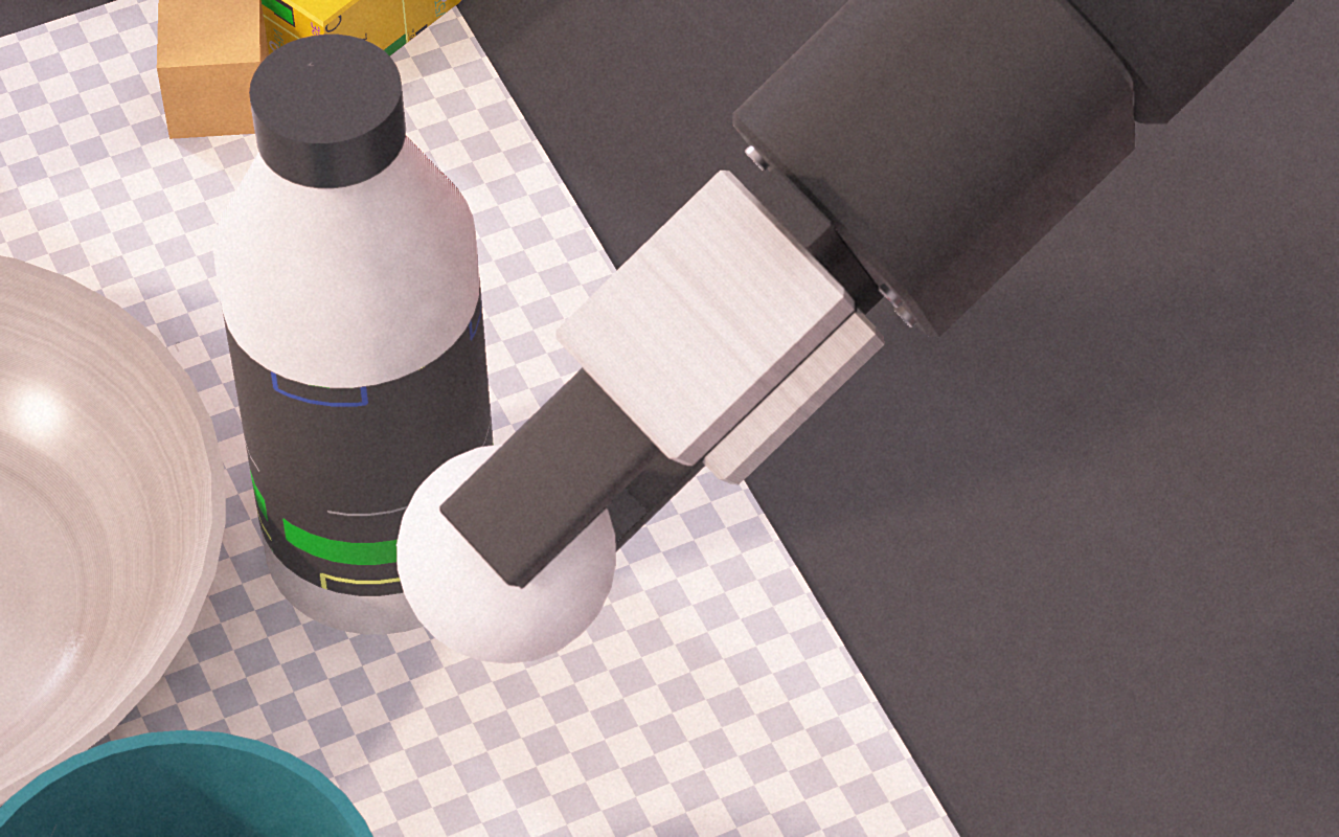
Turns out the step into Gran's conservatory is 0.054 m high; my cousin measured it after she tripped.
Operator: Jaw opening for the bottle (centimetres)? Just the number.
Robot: 5.3
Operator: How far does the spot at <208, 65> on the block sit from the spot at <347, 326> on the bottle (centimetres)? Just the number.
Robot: 18.1
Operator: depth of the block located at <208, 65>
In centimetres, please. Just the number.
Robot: 83.6
